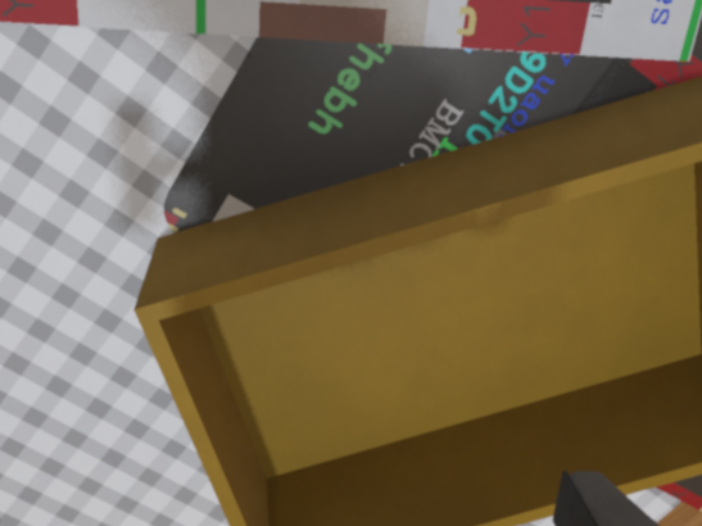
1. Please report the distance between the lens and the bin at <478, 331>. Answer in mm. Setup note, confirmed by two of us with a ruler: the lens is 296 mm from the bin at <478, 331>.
296 mm
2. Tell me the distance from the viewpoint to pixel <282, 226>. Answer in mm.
236 mm
